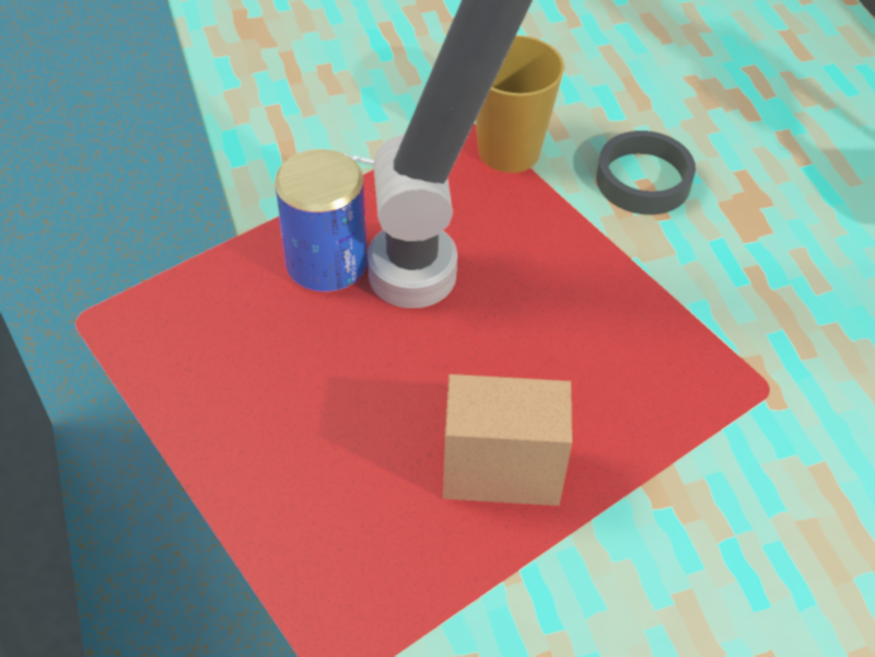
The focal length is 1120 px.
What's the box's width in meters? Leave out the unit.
0.09
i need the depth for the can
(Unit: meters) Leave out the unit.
0.921
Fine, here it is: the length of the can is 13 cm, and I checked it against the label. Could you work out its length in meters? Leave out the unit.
0.13
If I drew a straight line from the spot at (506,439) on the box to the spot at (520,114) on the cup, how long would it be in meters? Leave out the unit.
0.371
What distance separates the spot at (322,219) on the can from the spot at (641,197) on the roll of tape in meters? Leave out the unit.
0.327
